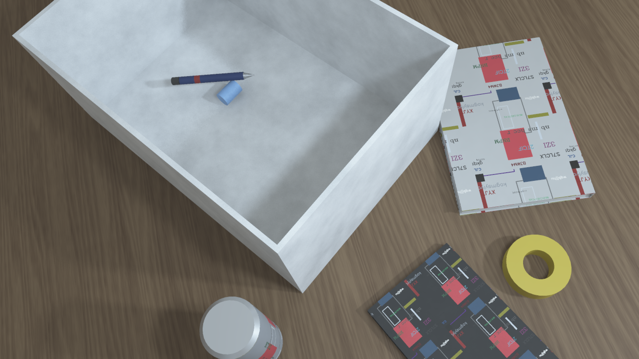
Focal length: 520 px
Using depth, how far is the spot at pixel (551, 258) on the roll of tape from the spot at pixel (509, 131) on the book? 15.8 centimetres.
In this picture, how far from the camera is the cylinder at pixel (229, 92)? 67.6 centimetres.
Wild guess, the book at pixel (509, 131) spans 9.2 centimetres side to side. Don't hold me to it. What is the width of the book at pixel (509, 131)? 15.3 centimetres.
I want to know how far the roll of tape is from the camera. 55.7 centimetres.
